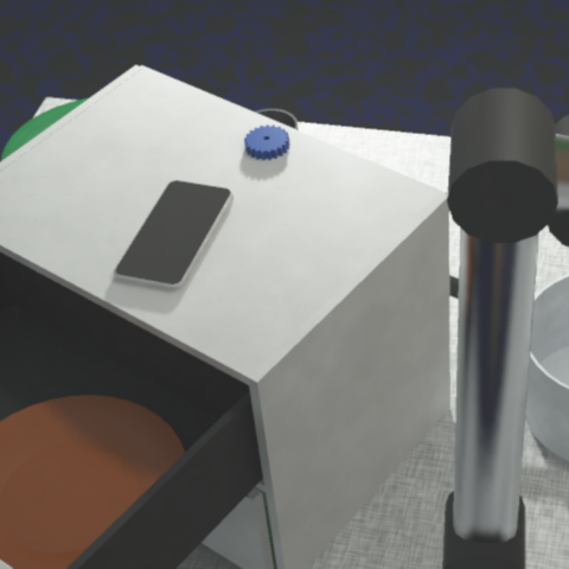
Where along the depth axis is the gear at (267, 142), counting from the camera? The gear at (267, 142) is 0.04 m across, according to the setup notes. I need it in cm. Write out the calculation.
Real size ≈ 4.0 cm (given)
Opposite edges: (246, 146), (288, 139)
Size in pixels = √((288 - 246)² + (146 - 139)²) = 43 px
Focal length ≈ 1380 px
Depth = focal length × real size / size in pixels = 1380 × 4.0 / 43 = 128.4 cm
